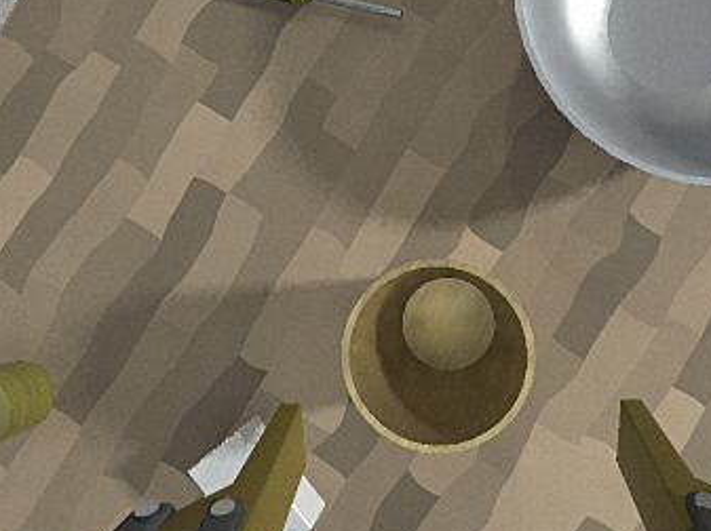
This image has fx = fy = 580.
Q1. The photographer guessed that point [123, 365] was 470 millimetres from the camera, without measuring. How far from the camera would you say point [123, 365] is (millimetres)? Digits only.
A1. 353

